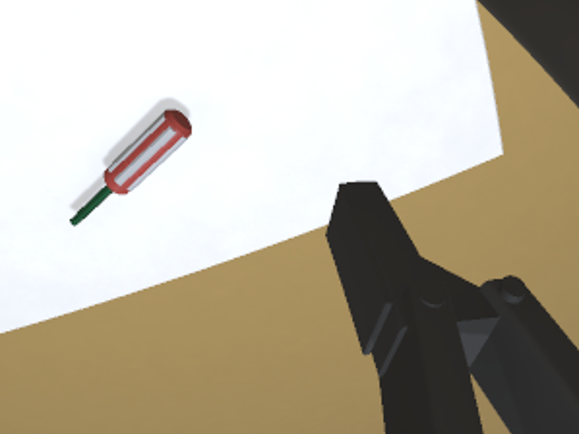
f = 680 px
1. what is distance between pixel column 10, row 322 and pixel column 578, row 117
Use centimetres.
~151.4 cm.
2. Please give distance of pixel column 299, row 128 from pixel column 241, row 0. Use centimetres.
~11.3 cm.
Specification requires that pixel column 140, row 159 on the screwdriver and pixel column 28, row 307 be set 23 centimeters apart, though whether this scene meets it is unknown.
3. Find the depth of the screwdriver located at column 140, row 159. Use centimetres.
~46.4 cm.
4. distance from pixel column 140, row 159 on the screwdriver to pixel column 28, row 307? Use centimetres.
~21.6 cm.
